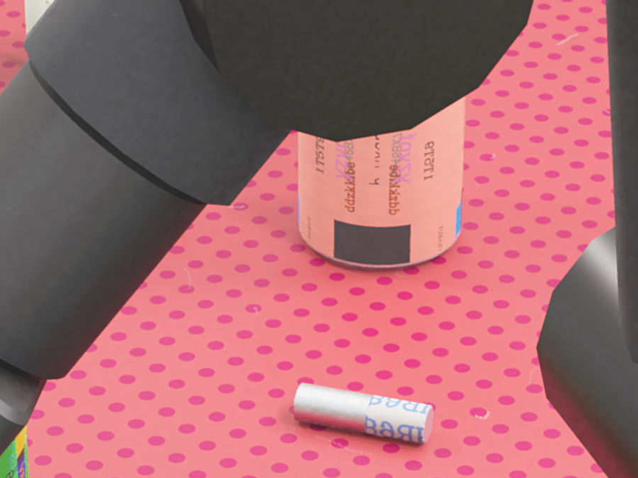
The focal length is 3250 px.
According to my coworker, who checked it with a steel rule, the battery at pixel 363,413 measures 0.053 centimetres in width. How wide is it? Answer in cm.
That 0.053 centimetres doesn't fit this picture. I'd estimate 1.4 centimetres.
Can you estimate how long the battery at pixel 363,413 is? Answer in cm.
Around 5.2 centimetres long.
